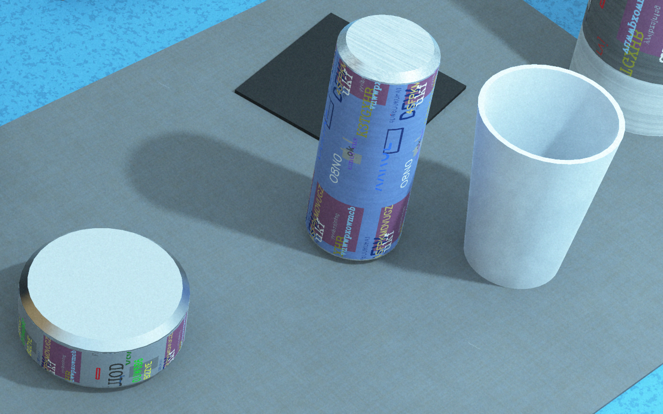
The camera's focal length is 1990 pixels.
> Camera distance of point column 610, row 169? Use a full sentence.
The range from the camera to point column 610, row 169 is 45.6 in.
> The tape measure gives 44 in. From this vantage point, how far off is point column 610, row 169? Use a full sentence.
The camera sees point column 610, row 169 at a depth of 44 in.
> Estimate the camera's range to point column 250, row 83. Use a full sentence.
The z-distance from the camera to point column 250, row 83 is 44.3 in.
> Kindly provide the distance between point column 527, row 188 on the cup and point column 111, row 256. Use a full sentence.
The direct distance between point column 527, row 188 on the cup and point column 111, row 256 works out to 8.1 in.
